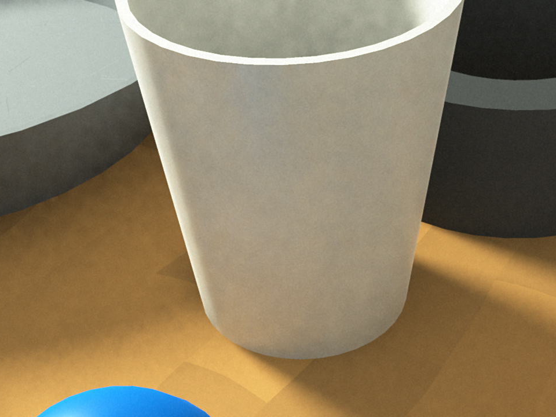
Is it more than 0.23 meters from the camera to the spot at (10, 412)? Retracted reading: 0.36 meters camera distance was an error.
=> yes
